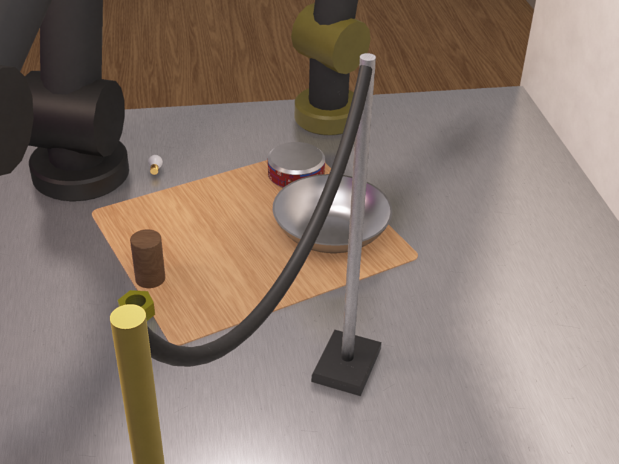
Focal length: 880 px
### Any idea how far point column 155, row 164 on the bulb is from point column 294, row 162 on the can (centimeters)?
Point column 155, row 164 on the bulb and point column 294, row 162 on the can are 20.9 centimetres apart.

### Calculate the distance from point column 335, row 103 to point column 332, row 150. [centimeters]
Measured in 3D, the distance from point column 335, row 103 to point column 332, row 150 is 7.9 centimetres.

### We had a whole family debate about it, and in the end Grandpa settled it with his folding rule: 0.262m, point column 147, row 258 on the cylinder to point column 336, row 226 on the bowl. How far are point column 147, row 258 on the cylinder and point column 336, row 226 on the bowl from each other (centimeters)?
Between point column 147, row 258 on the cylinder and point column 336, row 226 on the bowl, the distance is 26.2 centimetres.

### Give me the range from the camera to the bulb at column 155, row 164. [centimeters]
In camera coordinates, the bulb at column 155, row 164 has a depth of 125.6 centimetres.

